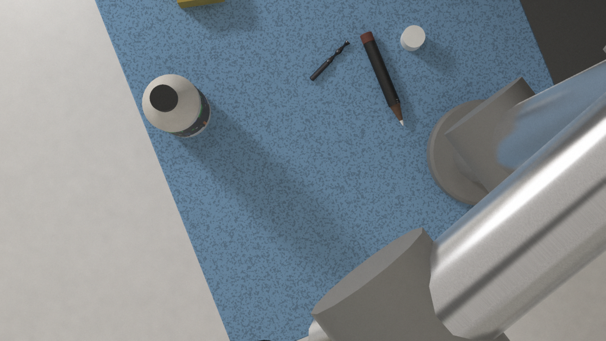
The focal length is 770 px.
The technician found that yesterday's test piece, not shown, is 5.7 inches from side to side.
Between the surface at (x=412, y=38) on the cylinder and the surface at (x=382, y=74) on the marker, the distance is 2.4 inches.
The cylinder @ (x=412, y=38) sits 39.7 inches from the camera.
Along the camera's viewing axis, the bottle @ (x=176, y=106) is 34.9 inches out.
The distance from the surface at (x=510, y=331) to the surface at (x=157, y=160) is 38 inches.
